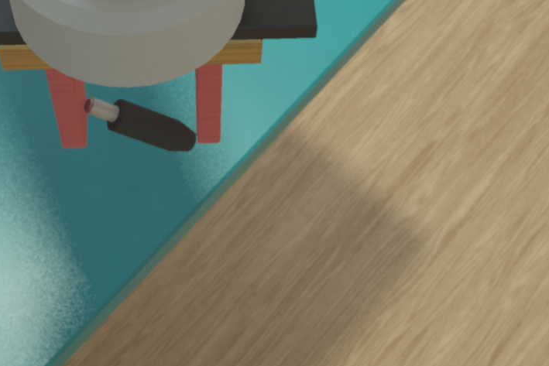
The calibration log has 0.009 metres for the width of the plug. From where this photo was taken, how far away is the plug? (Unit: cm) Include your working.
Physical size ≈ 0.9 cm (your figure)
Edge pixels: (134, 139), (145, 107)
Size in pixels = sqrt((145 - 134)^2 + (139 - 107)^2) = 34 px
Focal length ≈ 1000 px
Distance from the camera = focal length * physical size / size in pixels = 1000 * 0.9 / 34 = 26.5 cm
